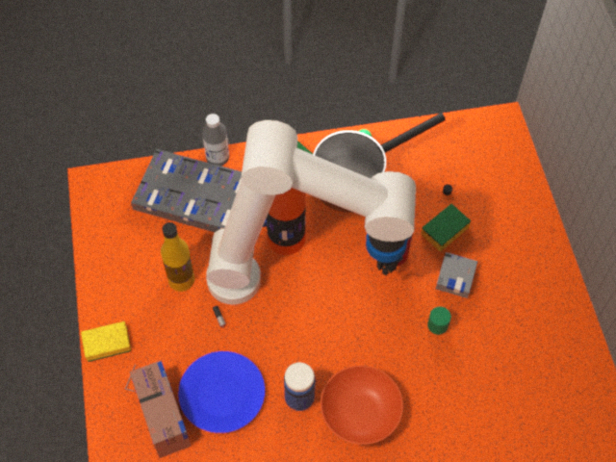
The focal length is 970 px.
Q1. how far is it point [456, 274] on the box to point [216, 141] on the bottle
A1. About 0.63 metres.

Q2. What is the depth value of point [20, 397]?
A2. About 2.83 metres.

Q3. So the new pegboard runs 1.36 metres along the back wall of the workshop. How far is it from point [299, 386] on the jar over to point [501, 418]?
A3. About 0.44 metres.

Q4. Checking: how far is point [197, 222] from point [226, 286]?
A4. About 0.21 metres.

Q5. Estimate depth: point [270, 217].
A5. About 2.09 metres.

